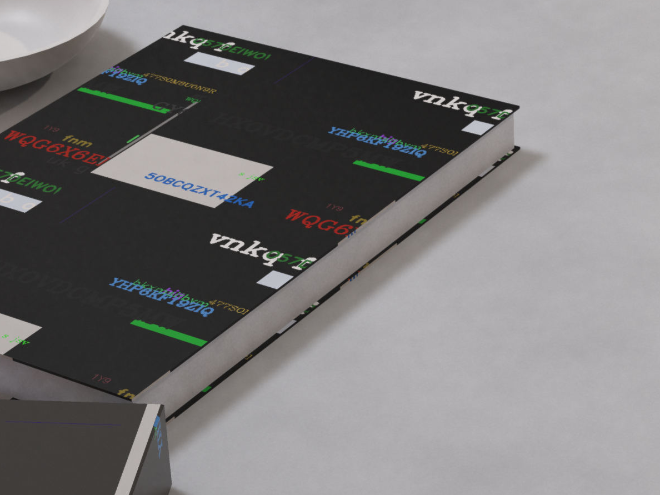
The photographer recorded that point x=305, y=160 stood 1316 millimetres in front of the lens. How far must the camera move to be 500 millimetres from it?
816 millimetres
